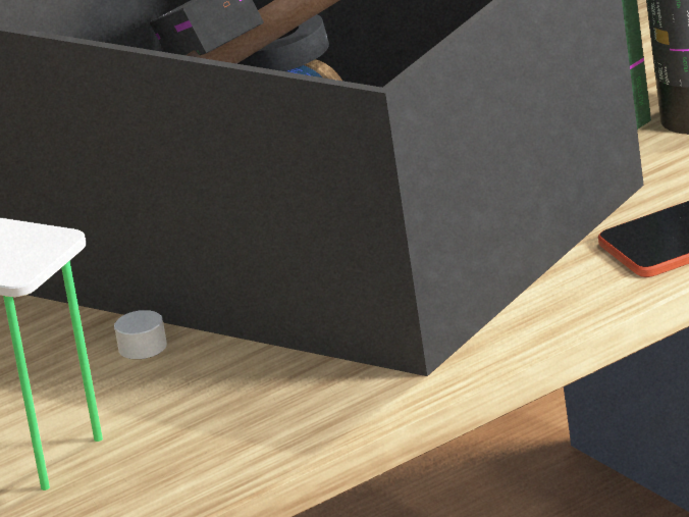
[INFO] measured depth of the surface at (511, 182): 3.19 meters
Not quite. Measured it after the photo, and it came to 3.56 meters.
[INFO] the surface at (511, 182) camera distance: 3.56 meters
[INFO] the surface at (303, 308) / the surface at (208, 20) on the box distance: 0.26 meters
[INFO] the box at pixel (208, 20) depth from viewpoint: 3.62 meters
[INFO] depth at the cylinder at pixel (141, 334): 3.58 meters
